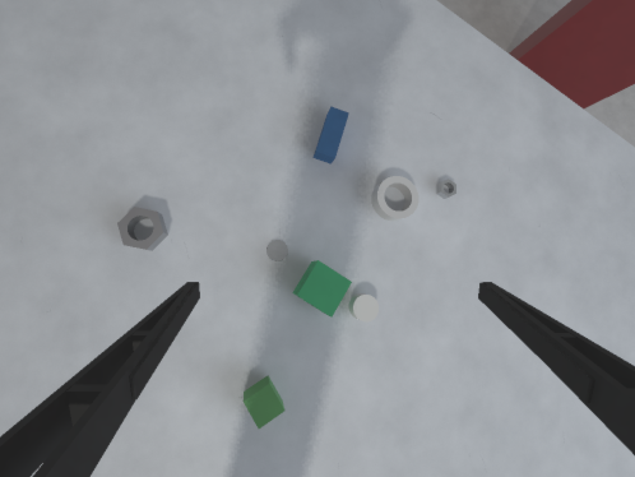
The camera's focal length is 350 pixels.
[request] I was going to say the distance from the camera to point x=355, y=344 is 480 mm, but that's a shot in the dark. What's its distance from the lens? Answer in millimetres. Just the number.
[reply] 383
